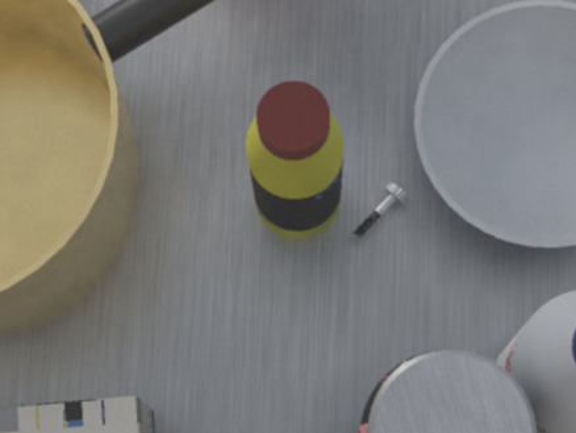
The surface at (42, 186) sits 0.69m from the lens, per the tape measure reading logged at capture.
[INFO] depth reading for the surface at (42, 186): 0.69m
